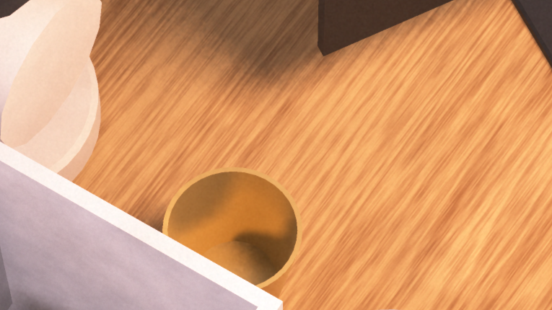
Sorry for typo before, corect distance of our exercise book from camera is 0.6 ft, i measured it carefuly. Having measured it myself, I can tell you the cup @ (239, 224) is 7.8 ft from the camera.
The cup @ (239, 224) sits 7.8 ft from the camera.
